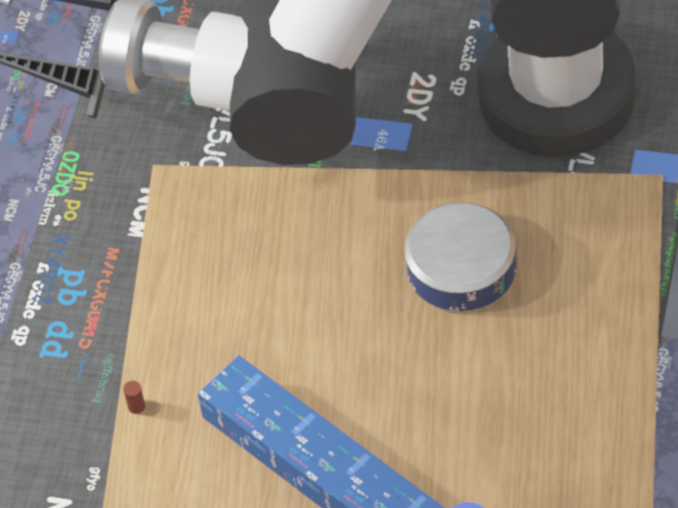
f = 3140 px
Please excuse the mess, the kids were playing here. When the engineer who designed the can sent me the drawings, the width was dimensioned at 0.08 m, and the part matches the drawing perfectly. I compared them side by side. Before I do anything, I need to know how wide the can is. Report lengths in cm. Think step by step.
Physical size ≈ 8.0 cm, as given
No estimate is needed, so the answer is 8.0 cm.
